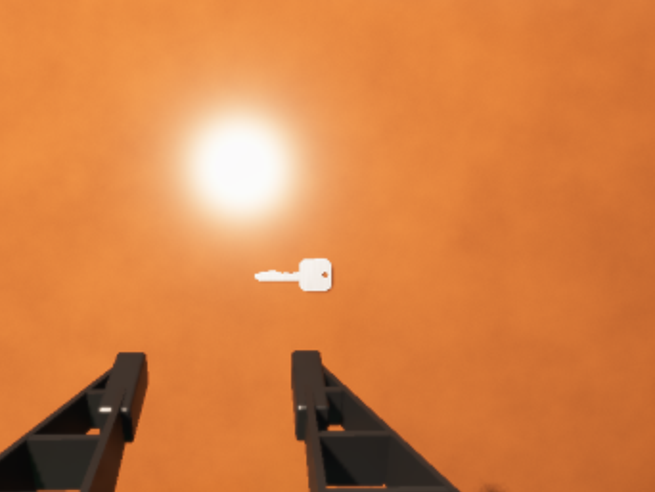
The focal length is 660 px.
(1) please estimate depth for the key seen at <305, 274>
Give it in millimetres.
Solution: 433 mm
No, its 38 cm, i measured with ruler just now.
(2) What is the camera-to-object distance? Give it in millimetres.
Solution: 380 mm
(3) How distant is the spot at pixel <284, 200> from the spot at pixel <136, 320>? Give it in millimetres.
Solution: 113 mm
